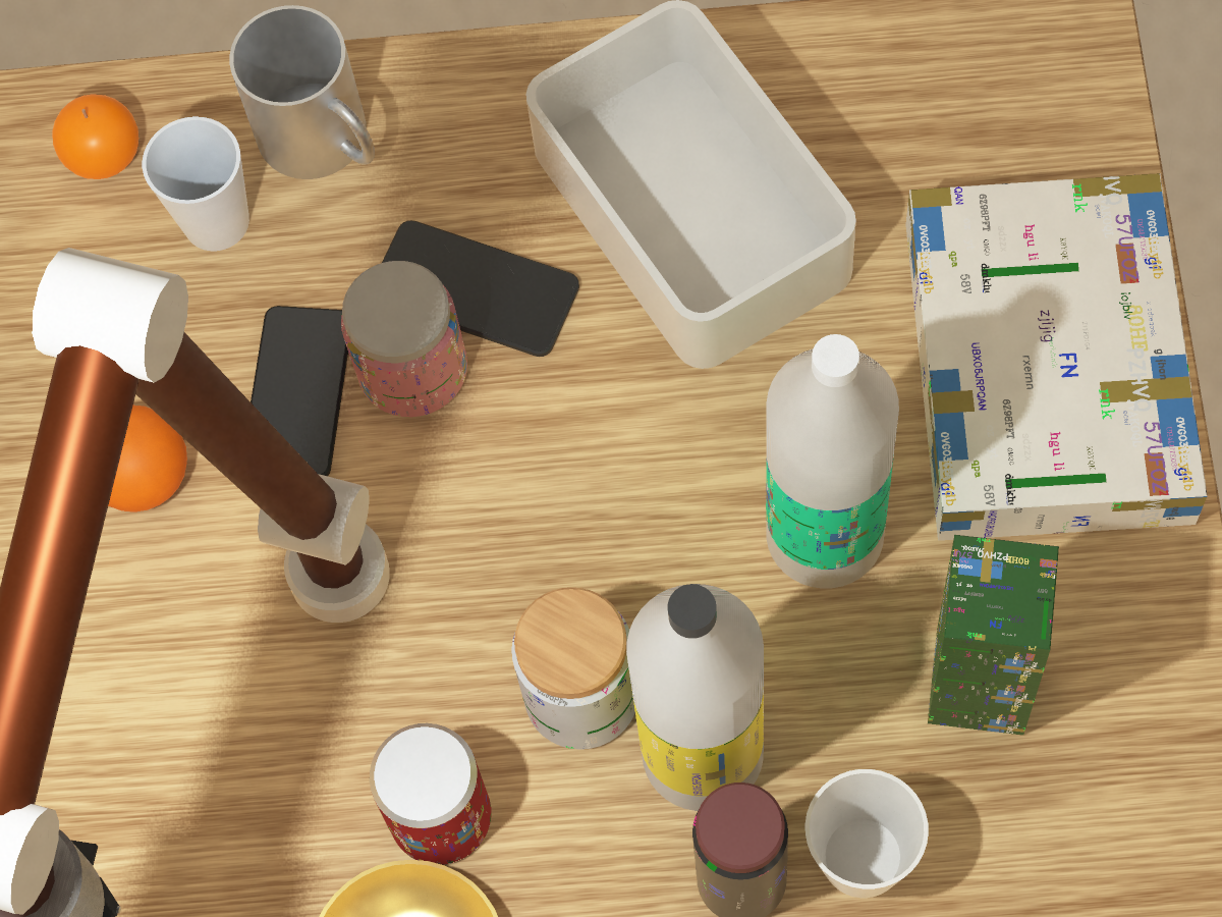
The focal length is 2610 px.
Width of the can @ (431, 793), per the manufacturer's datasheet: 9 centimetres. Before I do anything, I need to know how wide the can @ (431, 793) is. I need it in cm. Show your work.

Actual size = 9.0 cm (given)
So the width is 9.0 cm.
